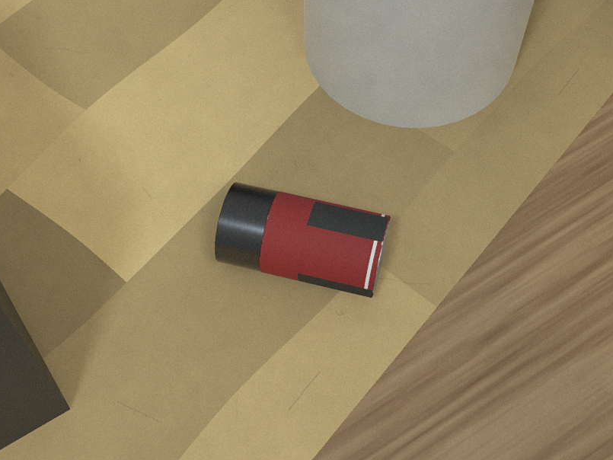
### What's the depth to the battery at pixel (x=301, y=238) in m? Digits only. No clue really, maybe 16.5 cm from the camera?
0.276

